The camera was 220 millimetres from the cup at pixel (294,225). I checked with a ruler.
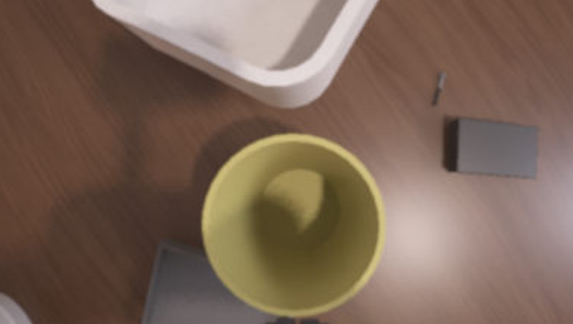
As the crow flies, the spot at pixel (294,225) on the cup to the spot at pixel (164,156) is 82 millimetres.
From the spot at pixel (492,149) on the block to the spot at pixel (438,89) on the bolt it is 43 millimetres.
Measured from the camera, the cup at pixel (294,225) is 220 millimetres away.
